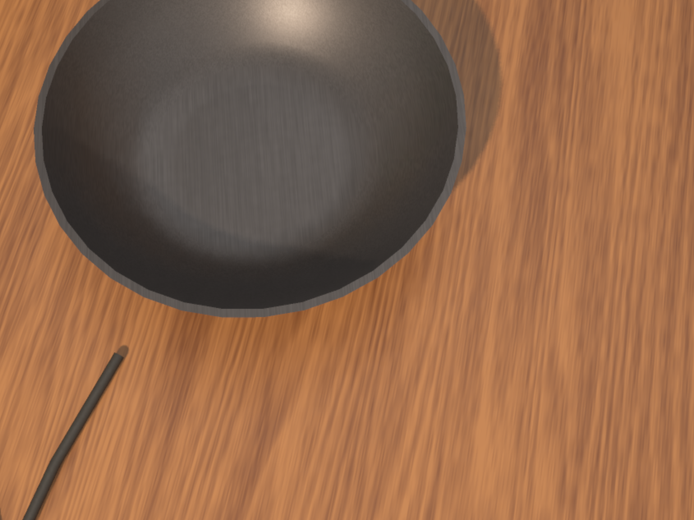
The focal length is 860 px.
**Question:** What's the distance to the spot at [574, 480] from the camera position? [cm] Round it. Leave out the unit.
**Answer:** 31

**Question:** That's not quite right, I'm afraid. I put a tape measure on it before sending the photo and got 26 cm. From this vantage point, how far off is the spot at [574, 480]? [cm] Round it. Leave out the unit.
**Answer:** 26

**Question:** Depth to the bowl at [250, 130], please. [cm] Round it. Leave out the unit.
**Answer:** 30

